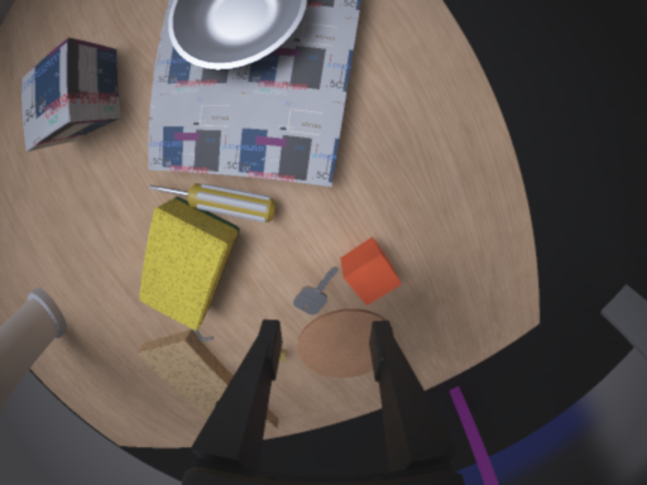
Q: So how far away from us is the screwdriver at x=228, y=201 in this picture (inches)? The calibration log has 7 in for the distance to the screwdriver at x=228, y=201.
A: 7 in
